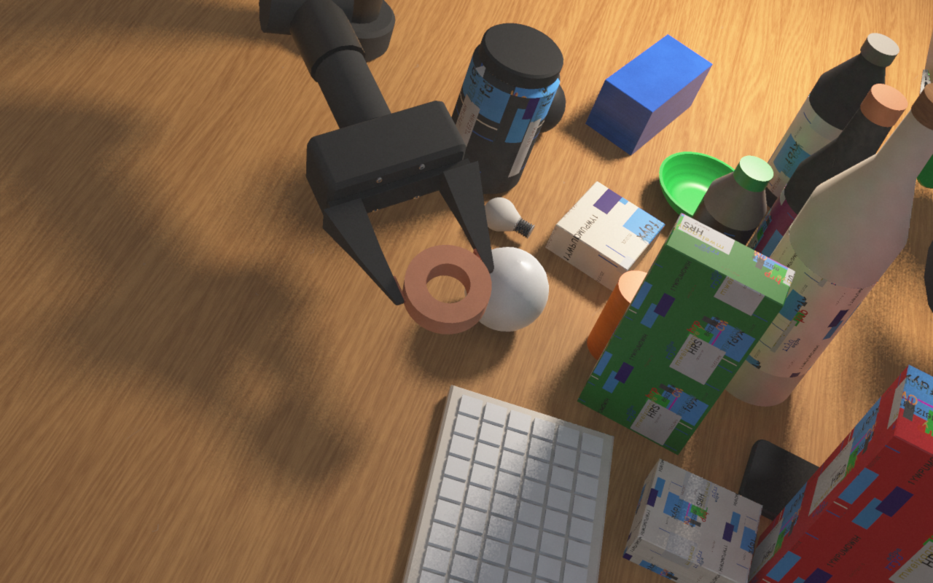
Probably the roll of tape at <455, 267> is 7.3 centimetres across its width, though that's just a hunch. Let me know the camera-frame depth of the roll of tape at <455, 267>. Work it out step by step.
Physical size ≈ 6.2 cm
Edges: (404, 281), (489, 298)
Size in pixels = √((489 - 404)² + (298 - 281)²) = 87 px
Focal length ≈ 1220 px
Distance from the camera = focal length · physical size / size in pixels = 1220 · 6.2 / 87 = 86.9 cm
